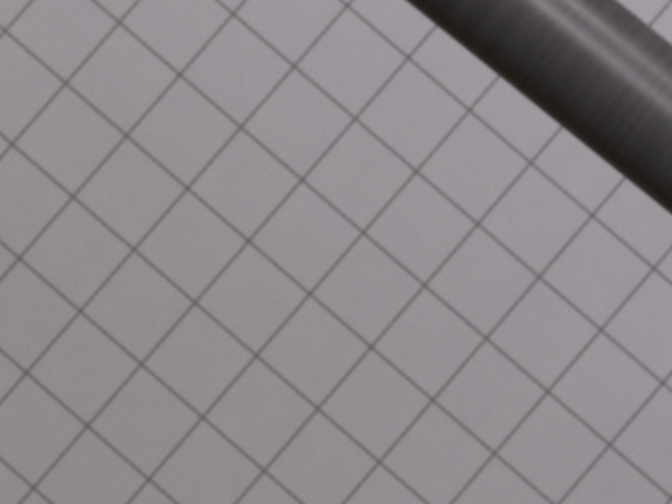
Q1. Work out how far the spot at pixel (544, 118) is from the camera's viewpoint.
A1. Roughly 841 mm

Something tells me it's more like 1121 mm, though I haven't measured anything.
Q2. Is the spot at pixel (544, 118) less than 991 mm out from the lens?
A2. Yes

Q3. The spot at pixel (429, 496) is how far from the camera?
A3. Roughly 837 mm

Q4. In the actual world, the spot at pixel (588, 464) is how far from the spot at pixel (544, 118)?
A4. Roughly 76 mm

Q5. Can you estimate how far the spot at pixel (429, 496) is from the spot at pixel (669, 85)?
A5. Roughly 306 mm

